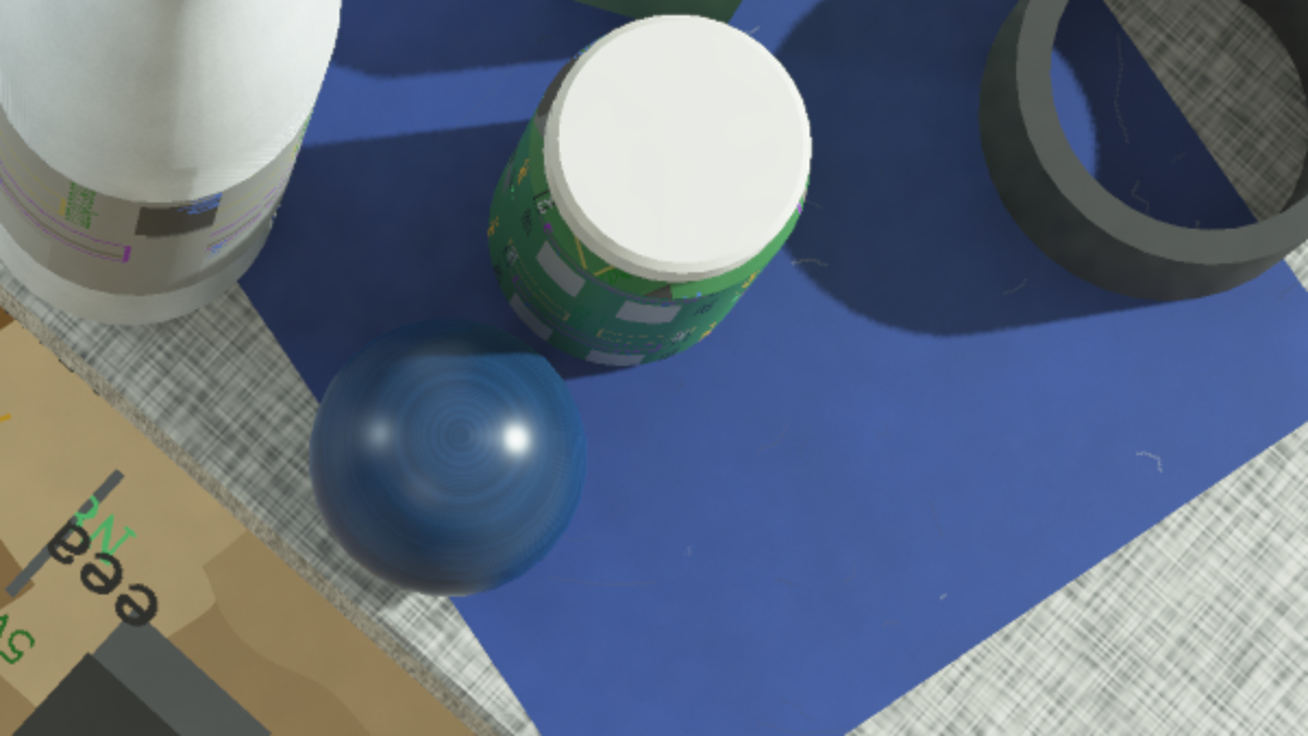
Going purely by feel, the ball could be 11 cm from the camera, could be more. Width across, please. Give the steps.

Depth ≈ 132.5 cm
Opposite edges: (324, 396), (572, 519)
Size in pixels = sqrt((572 - 324)^2 + (519 - 396)^2) = 277 px
Focal length ≈ 5580 px
True size = depth * size in pixels / focal length = 132.5 * 277 / 5580 = 6.6 cm
